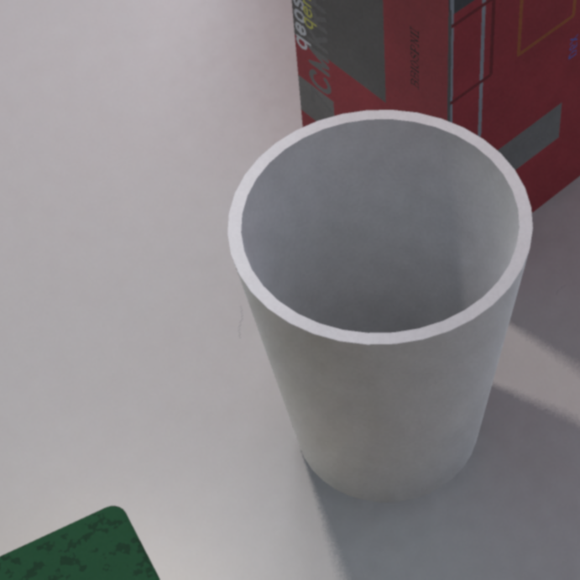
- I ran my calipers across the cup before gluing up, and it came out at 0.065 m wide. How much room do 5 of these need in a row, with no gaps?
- 0.325 m.
